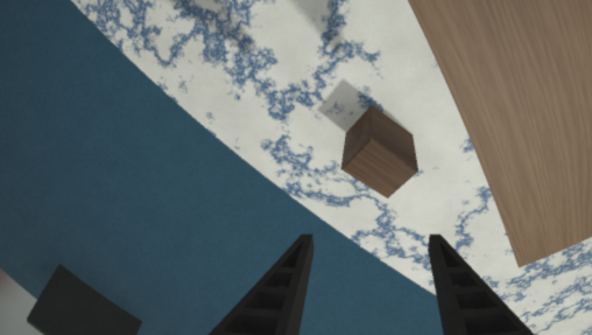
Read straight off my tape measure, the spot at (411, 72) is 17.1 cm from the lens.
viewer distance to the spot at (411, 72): 17.1 cm.
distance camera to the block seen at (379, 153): 16.3 cm.
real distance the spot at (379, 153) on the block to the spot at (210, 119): 10.6 cm.
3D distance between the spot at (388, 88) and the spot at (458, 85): 3.7 cm.
